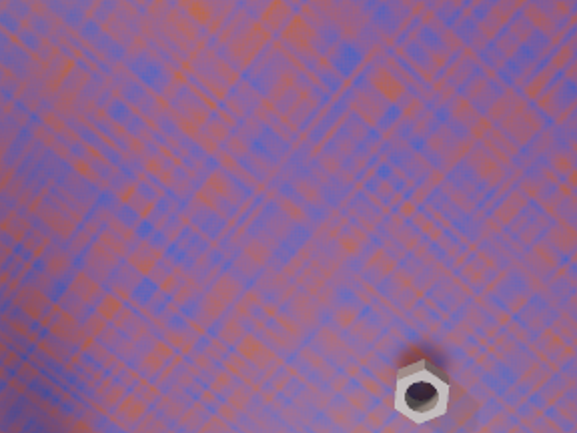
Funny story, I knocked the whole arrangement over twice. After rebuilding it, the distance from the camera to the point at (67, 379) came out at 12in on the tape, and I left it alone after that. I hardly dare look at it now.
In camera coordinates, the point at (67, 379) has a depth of 12in.
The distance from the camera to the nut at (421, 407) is 10.6in.
